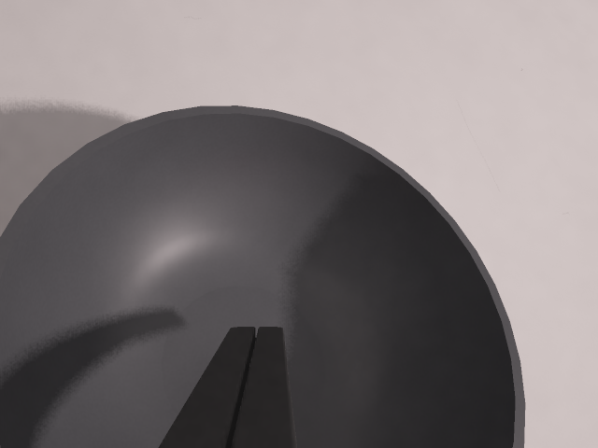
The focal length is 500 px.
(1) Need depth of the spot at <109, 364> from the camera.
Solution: 13cm
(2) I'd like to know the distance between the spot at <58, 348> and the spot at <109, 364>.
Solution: 1.6cm
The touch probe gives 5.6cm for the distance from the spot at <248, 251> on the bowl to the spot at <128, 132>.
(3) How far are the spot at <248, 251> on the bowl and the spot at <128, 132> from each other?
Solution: 5.6cm
